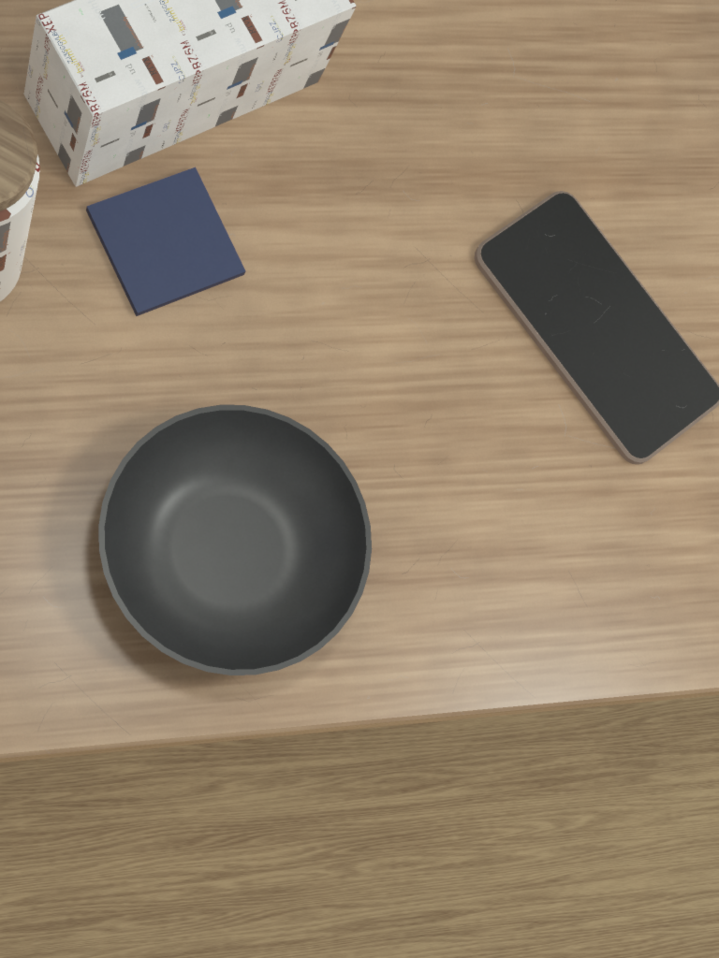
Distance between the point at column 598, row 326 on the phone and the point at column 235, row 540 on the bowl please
Roughly 253 mm.
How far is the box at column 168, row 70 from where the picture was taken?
The camera is 928 mm from the box at column 168, row 70.
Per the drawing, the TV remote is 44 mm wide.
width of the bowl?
Something like 144 mm.
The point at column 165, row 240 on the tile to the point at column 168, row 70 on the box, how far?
Roughly 106 mm.
